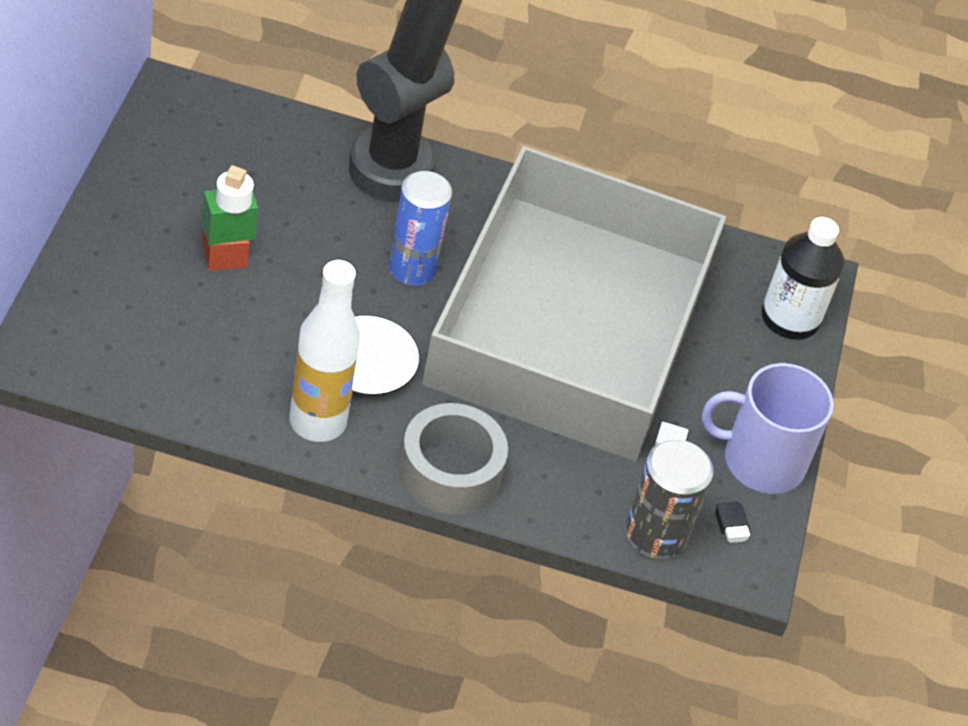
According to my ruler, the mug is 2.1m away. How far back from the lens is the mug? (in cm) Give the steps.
Depth = 210.0 cm (as stated)
Answer: 210.0 cm
